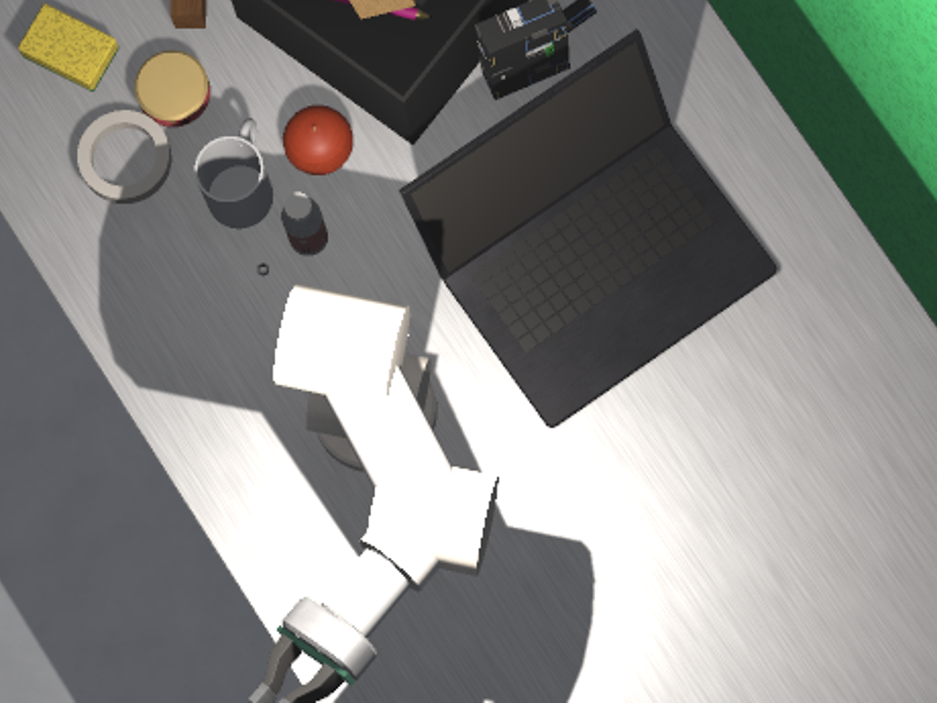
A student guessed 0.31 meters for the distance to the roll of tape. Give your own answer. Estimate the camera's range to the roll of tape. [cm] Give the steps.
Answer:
Actual size ≈ 10.5 cm
Edges: (78, 156), (170, 156)
Size in the image = 170 - 78 = 92 px
Focal length ≈ 3530 px
Depth = focal length × actual size / size in the image = 3530 × 10.5 / 92 = 402.9 cm
